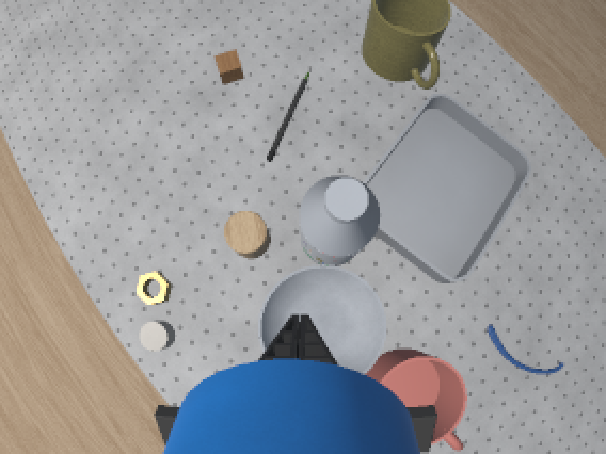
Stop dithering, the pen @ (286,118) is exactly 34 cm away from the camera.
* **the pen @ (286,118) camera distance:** 34 cm
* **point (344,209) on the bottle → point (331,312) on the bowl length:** 13 cm
